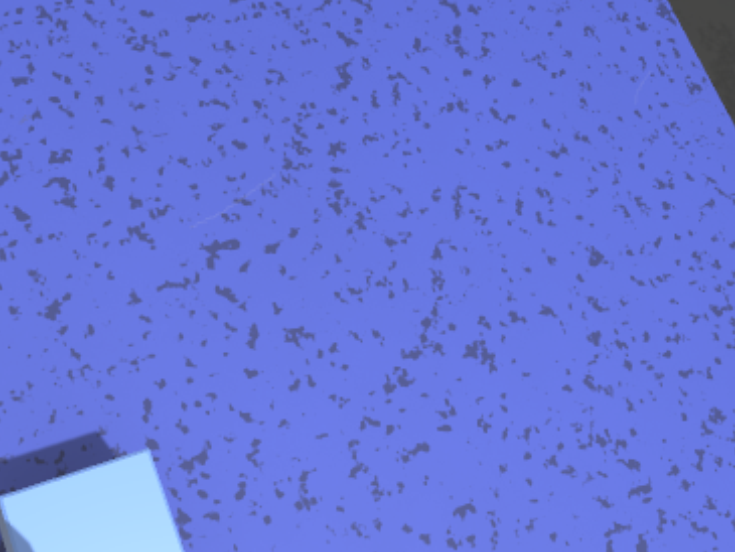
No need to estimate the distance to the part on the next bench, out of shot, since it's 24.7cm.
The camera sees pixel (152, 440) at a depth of 20cm.
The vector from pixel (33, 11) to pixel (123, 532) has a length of 13.3cm.
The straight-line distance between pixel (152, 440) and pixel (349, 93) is 10.5cm.
